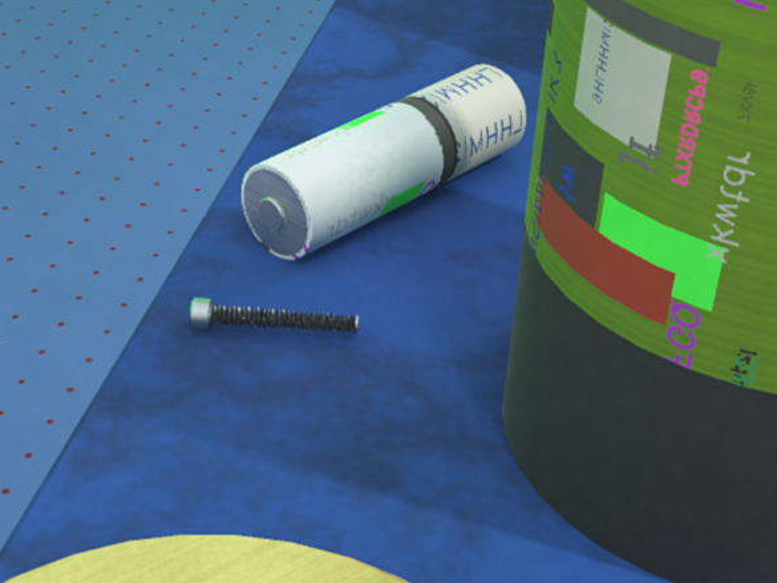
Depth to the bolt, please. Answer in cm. It's roughly 27.3 cm from the lens.
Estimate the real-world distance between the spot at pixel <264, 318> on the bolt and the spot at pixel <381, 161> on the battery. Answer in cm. Approximately 4.7 cm.
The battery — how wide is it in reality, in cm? Around 2 cm across.
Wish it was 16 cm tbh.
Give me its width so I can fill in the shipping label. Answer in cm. That'd be about 2 cm.
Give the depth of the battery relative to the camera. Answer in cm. 29.7 cm, roughly.
